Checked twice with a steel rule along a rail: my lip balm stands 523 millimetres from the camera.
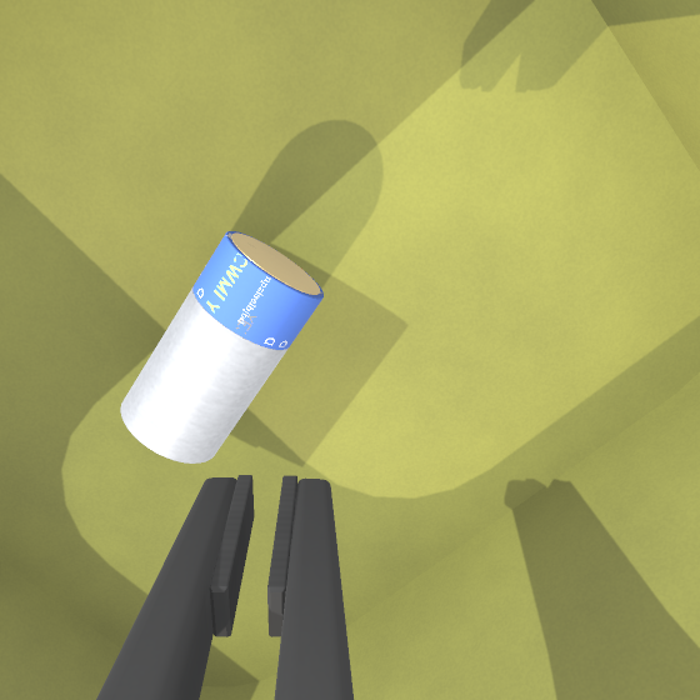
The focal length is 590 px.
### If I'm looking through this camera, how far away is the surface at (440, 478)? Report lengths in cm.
17 cm.

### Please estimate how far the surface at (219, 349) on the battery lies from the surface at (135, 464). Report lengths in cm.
5.9 cm.

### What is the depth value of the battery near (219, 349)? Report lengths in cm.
12.7 cm.

